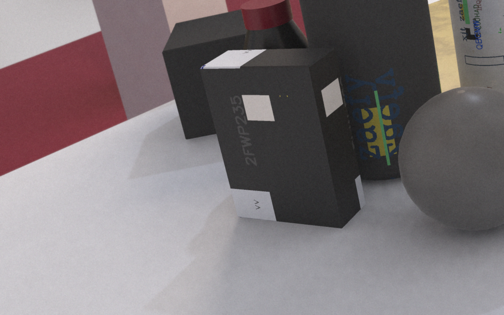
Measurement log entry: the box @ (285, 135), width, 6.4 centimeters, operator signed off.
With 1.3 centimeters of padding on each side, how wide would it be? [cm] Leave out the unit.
9
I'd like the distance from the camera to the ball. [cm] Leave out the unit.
34.9
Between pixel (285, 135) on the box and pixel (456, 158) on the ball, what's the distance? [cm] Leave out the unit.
8.5
